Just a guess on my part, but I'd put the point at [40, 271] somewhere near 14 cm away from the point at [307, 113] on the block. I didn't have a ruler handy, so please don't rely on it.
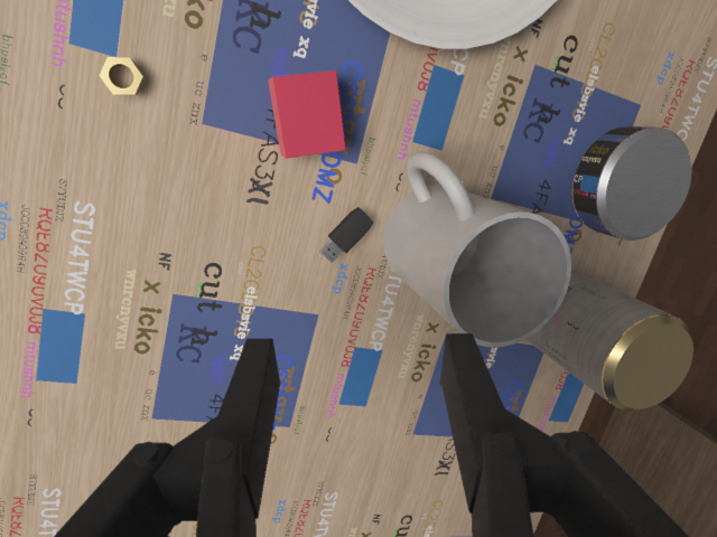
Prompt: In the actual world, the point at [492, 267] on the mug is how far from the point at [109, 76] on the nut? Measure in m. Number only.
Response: 0.269

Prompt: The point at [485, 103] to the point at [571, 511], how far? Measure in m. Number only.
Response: 0.292

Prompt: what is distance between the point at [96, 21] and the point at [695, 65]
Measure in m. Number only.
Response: 0.425

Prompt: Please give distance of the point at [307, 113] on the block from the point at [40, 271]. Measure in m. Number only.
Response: 0.192

